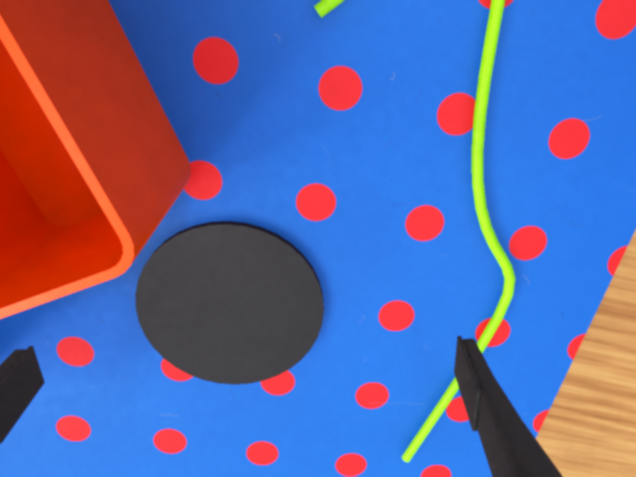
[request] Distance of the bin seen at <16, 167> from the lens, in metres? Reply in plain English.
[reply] Around 0.233 meters.
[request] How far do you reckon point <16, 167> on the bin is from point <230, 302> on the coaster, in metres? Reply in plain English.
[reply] My estimate is 0.107 meters.
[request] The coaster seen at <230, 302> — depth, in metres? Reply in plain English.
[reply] Approximately 0.259 meters.
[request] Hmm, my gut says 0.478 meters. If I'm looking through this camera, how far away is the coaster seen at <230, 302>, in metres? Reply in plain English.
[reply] Estimated at 0.259 meters.
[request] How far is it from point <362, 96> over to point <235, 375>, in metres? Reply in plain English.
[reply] I get 0.152 meters.
